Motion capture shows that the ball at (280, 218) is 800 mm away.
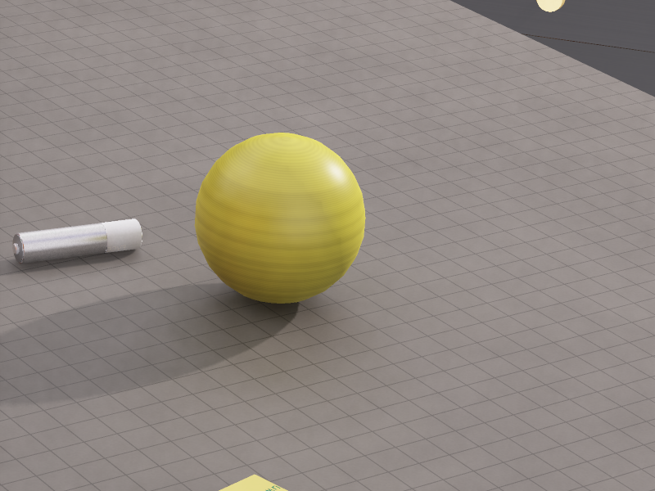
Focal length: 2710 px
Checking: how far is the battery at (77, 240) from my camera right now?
846 mm
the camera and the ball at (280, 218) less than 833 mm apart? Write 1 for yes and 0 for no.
1
